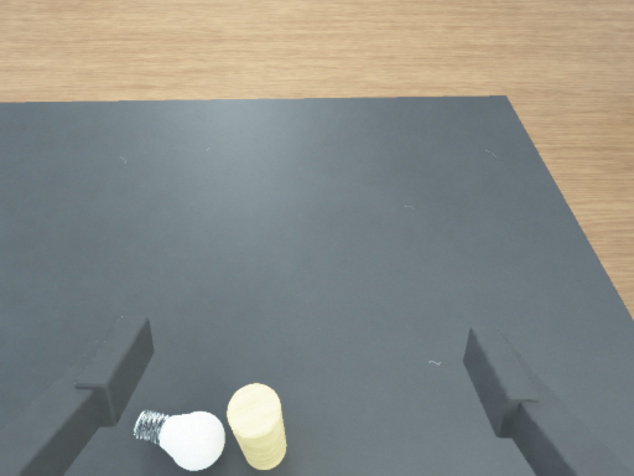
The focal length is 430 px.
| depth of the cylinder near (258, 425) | 0.204 m |
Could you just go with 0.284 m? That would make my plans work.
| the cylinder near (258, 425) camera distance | 0.204 m |
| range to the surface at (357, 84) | 1.716 m |
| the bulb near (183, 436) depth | 0.239 m |
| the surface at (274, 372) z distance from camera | 0.294 m |
